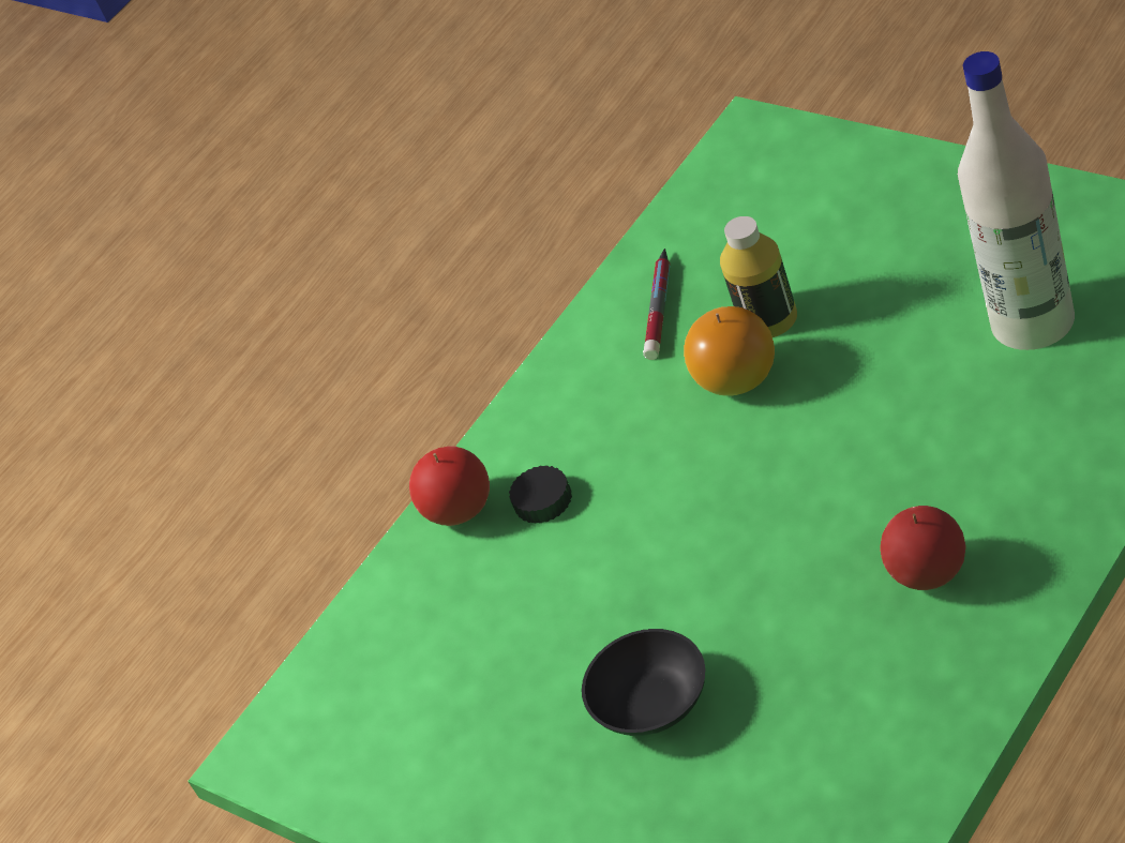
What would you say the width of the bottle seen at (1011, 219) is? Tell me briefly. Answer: 0.07m, roughly.
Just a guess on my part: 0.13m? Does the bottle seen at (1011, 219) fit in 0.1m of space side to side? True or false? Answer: True.
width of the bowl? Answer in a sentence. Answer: I'd estimate 0.1m.
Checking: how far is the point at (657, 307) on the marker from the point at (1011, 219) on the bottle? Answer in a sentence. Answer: My estimate is 0.4m.
